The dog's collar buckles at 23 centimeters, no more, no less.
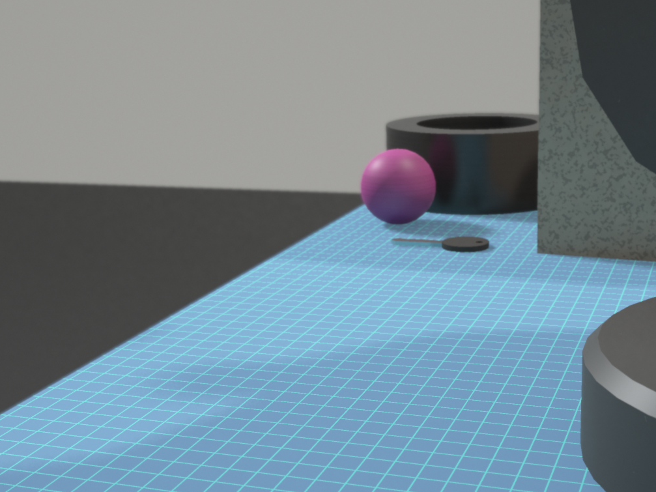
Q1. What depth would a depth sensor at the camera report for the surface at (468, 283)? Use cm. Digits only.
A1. 48.7

